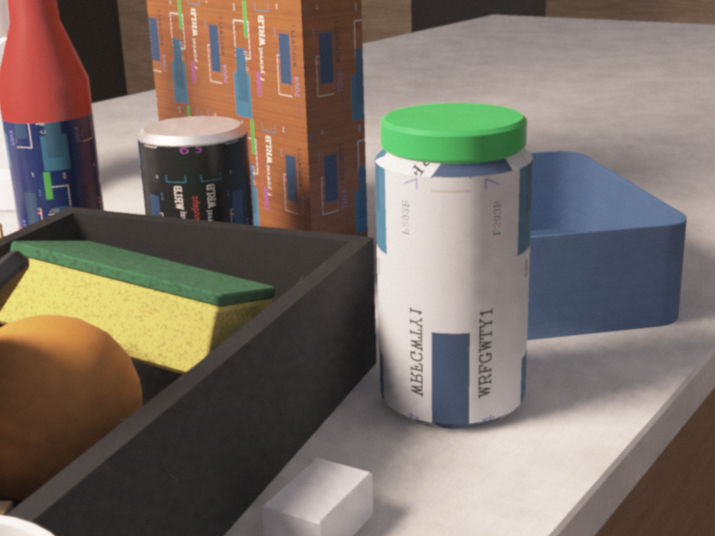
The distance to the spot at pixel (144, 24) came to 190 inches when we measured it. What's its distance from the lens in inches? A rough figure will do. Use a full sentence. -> The spot at pixel (144, 24) has a depth from the camera of 190 inches.
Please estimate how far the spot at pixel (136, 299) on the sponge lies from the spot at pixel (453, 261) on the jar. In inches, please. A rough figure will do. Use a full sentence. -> Going straight from the spot at pixel (136, 299) on the sponge to the spot at pixel (453, 261) on the jar covers 6 inches.
